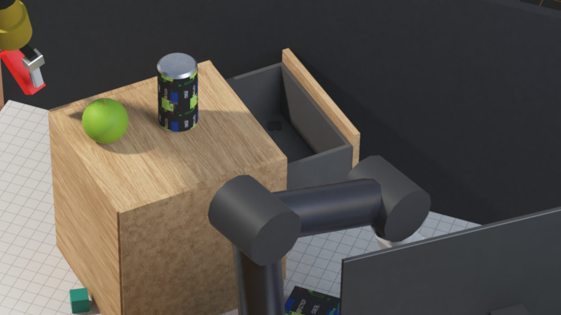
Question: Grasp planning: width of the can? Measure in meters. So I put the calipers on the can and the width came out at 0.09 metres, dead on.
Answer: 0.09 metres

